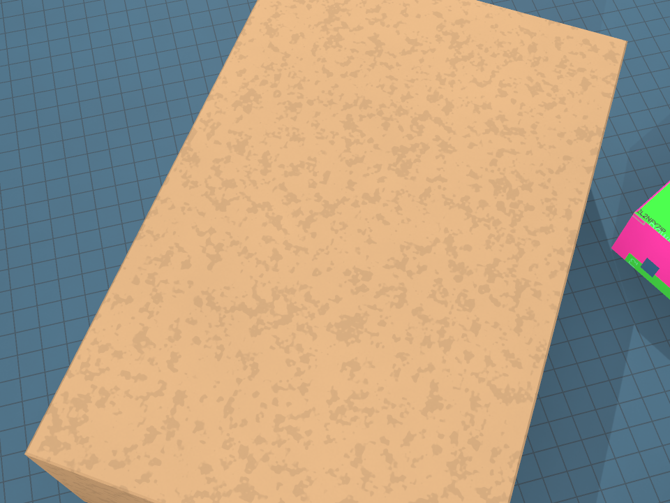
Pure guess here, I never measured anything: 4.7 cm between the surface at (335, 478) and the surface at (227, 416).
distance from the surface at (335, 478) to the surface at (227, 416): 4.3 cm.
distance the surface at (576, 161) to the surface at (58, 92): 27.3 cm.
